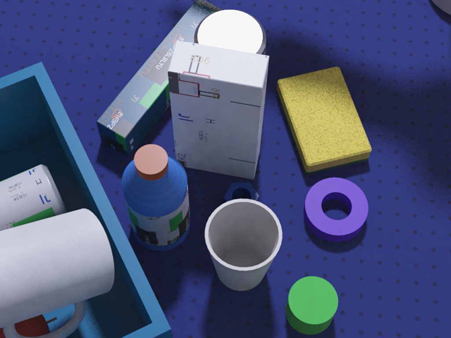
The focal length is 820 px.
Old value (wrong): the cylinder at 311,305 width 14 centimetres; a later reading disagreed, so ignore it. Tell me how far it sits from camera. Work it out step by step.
Physical size ~ 4.7 cm
Endpoints: (287, 299), (335, 311)
Size in pixels = sqrt((335 - 287)**2 + (311 - 299)**2) = 49 px
Depth = focal length * physical size / size in pixels = 820 * 4.7 / 49 = 78.7 cm
